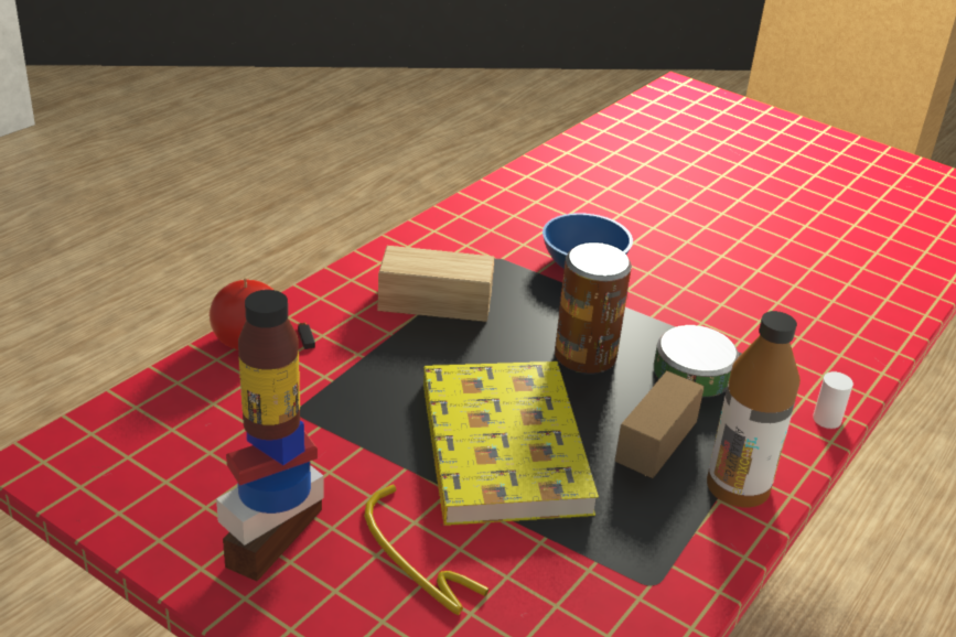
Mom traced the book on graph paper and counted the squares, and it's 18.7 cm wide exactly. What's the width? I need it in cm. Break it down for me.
Physical size = 18.7 cm (as stated)
No estimate is needed, so the answer is 18.7 cm.
